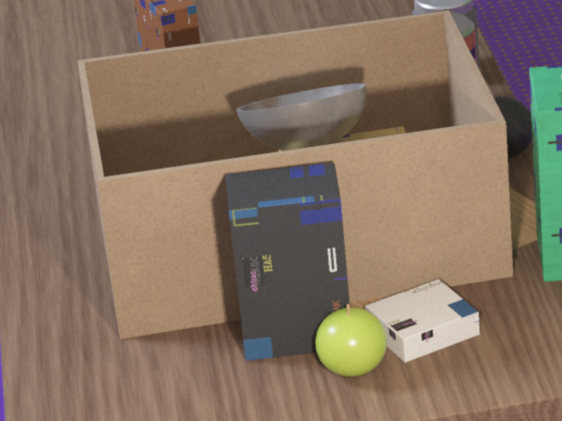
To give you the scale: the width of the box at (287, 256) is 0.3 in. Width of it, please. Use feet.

It looks closer to 0.3 feet, so I'd double-check that 0.3 in.

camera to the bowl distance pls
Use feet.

Approximately 7.5 feet.

